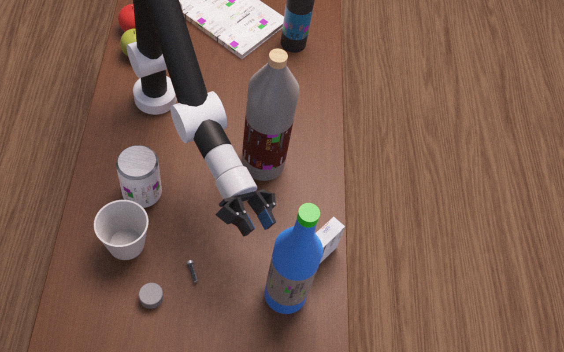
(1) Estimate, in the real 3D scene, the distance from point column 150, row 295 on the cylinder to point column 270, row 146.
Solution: roughly 33.7 centimetres
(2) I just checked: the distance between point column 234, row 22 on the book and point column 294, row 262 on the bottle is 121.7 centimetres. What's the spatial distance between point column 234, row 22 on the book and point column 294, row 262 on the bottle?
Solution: 121.7 centimetres
